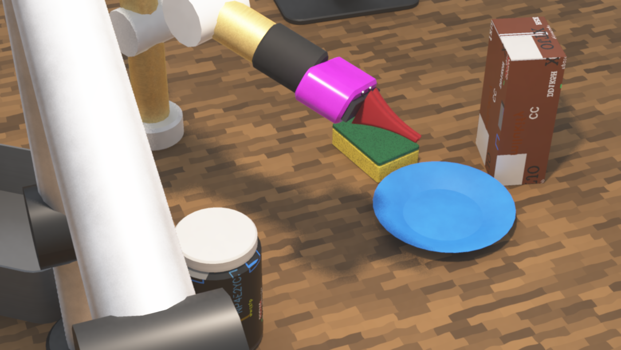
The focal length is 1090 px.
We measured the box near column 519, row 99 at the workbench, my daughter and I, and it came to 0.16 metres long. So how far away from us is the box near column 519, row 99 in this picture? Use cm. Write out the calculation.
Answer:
Physical size ≈ 16.0 cm (given)
Endpoints: (510, 185), (531, 17)
Size in pixels = √((531 - 510)² + (185 - 17)²) = 169 px
Distance = focal length × physical size / size in pixels = 1090 × 16.0 / 169 = 103.2 cm
